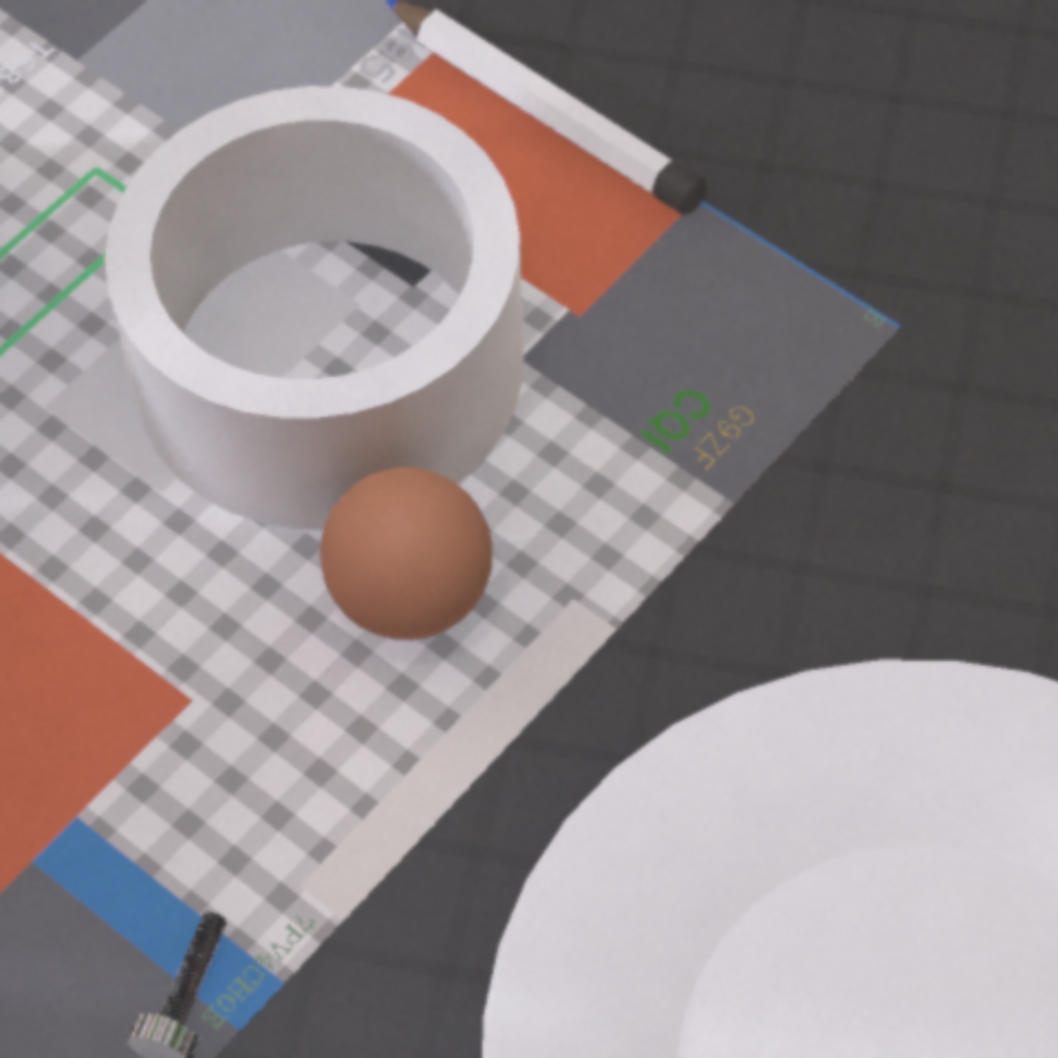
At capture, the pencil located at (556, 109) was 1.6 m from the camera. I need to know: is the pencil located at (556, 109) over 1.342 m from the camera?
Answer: yes
